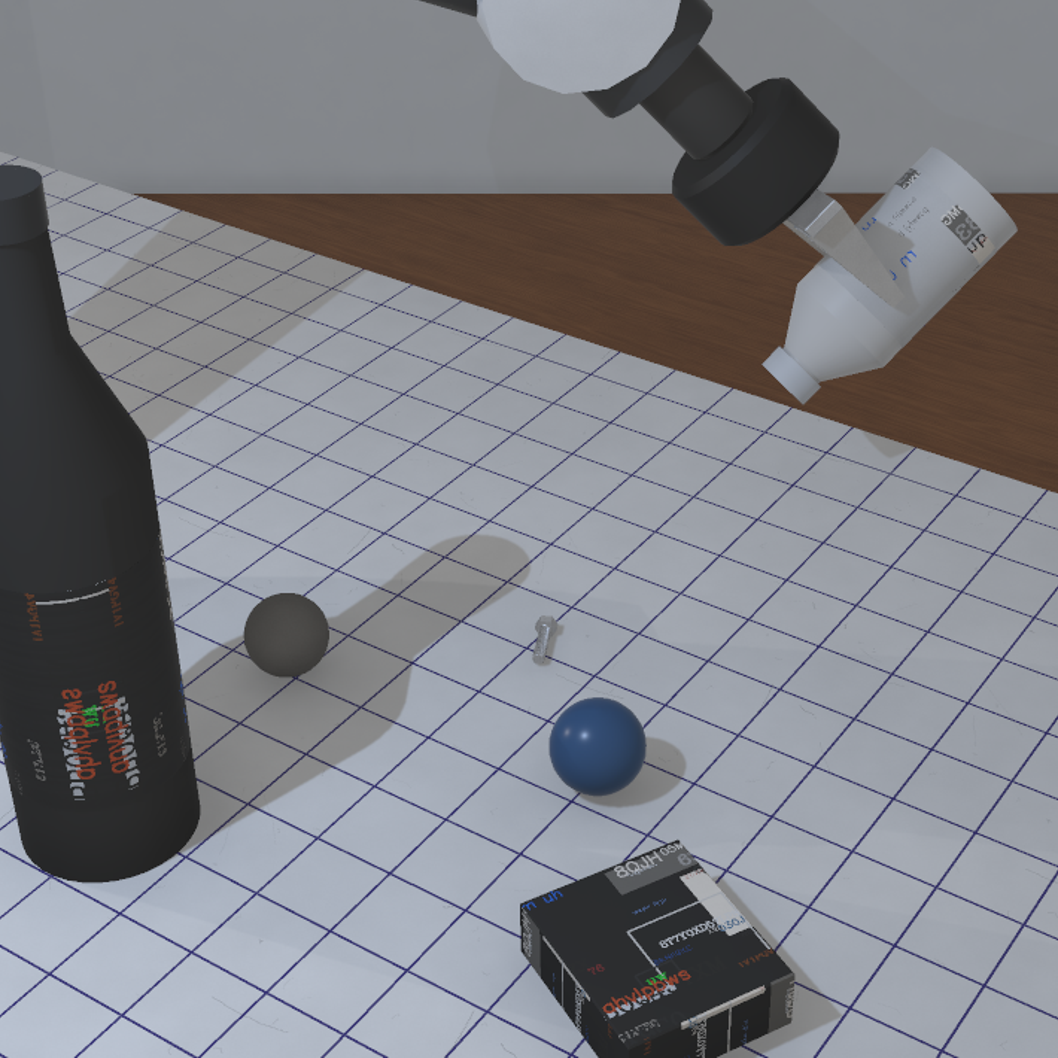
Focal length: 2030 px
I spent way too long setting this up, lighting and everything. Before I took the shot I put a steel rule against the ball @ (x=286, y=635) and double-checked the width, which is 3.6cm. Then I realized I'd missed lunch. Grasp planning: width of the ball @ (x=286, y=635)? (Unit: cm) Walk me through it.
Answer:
Real span ~ 3.6 cm, as given
There's nothing to calculate: the width is 3.6 cm.
